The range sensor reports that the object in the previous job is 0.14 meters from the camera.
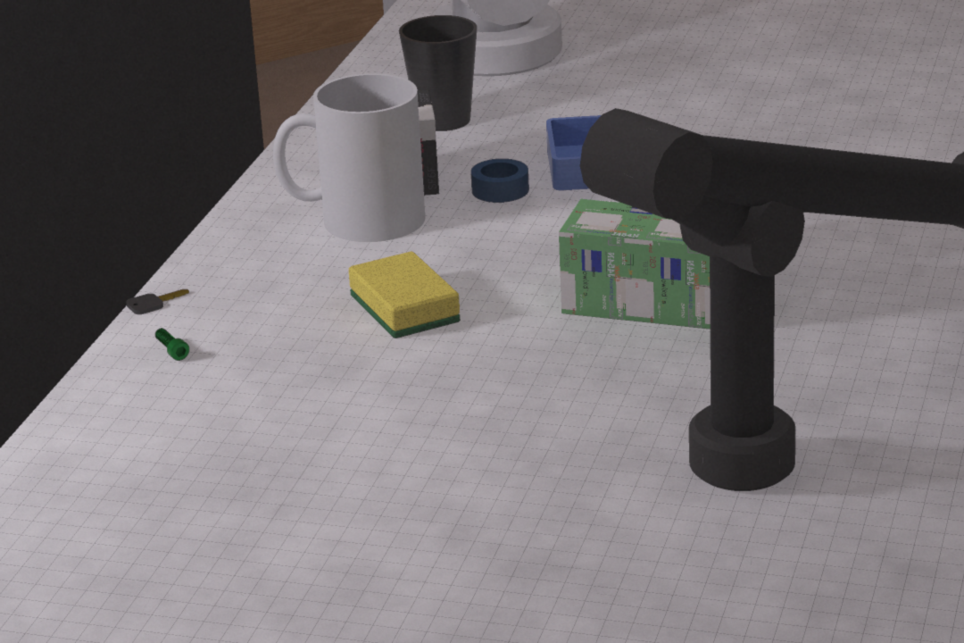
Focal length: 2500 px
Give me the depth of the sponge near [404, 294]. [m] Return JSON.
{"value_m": 1.9}
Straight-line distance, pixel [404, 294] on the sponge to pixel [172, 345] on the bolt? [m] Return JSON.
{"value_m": 0.18}
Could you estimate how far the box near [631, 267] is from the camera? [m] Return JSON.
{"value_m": 1.88}
